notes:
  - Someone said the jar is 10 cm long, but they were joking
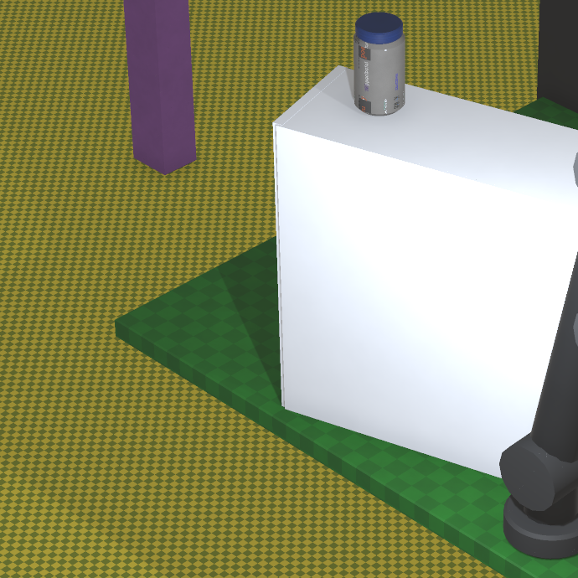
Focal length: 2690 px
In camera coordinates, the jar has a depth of 315 cm.
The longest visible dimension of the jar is 12 cm.
